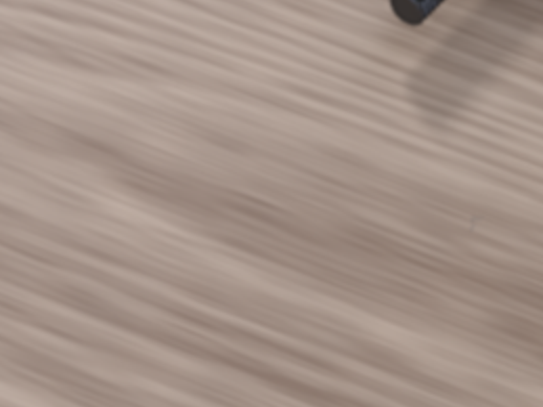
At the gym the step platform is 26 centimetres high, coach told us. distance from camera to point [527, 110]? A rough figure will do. Roughly 39 centimetres.
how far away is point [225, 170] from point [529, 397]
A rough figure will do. Roughly 7 centimetres.
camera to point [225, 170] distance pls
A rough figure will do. Roughly 38 centimetres.
